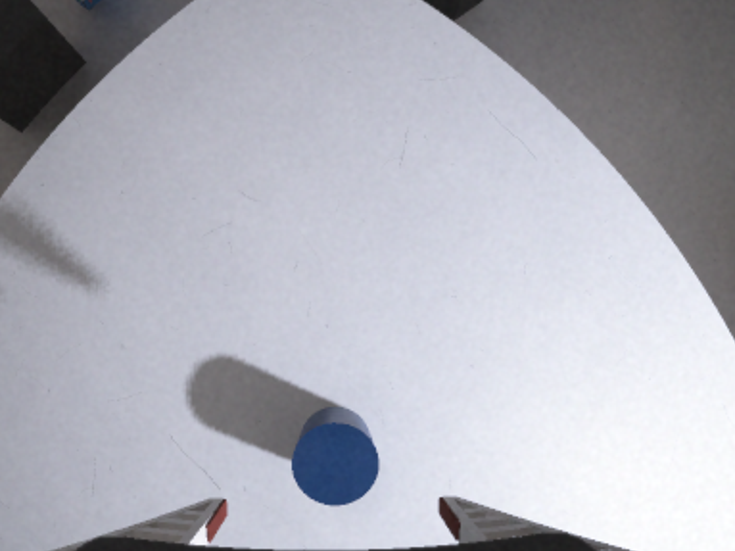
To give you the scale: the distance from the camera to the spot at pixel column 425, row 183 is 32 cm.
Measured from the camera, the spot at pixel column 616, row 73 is 150.7 cm away.
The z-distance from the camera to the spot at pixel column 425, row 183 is 32 cm.
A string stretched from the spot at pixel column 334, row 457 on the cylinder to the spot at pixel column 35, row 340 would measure 26.5 cm.
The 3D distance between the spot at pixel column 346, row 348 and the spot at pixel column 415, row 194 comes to 12.3 cm.
